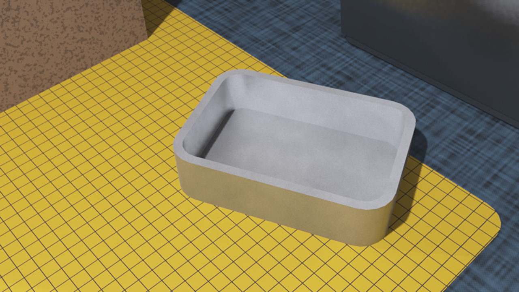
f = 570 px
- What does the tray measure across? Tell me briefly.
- My estimate is 13.6 centimeters.
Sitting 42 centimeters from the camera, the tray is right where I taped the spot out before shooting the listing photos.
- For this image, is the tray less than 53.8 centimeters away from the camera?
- Yes.
